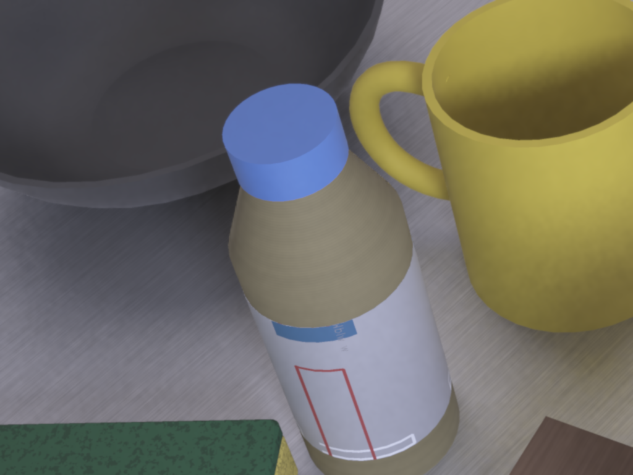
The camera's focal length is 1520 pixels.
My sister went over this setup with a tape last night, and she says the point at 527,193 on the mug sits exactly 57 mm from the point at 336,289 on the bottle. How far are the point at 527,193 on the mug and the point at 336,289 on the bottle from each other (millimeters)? 57 mm.
